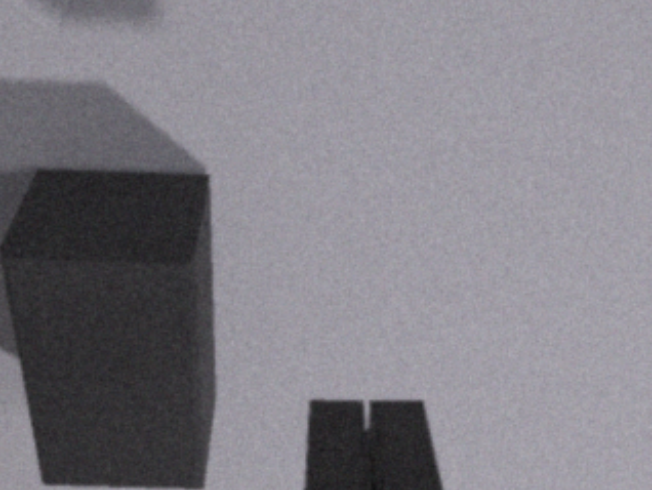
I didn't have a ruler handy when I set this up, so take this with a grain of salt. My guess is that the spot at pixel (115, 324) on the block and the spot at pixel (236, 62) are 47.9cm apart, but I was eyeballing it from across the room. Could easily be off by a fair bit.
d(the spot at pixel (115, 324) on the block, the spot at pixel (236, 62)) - 5.2cm
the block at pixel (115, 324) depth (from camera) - 16.4cm
